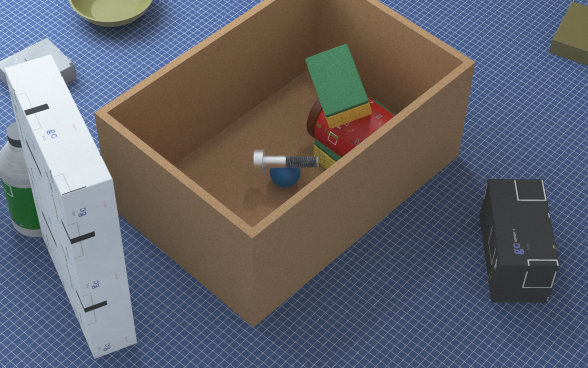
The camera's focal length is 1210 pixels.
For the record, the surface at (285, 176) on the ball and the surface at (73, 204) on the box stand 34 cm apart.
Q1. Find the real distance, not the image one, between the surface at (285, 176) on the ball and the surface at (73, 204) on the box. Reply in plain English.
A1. The segment joining the surface at (285, 176) on the ball and the surface at (73, 204) on the box has a length of 34 cm.

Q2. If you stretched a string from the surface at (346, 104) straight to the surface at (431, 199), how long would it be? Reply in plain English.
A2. Taking depth into account, the surface at (346, 104) and the surface at (431, 199) are 14.8 cm apart.

